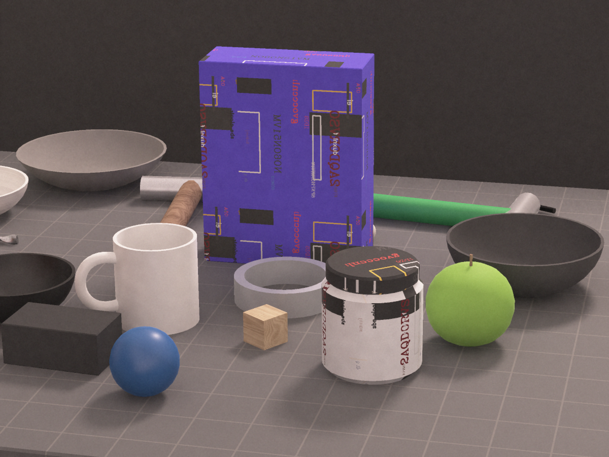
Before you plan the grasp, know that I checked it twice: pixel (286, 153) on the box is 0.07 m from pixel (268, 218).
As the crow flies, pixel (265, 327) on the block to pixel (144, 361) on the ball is 0.15 m.
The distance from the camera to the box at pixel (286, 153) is 1.64 m.
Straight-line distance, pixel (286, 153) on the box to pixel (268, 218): 0.07 m.
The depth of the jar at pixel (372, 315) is 1.39 m.
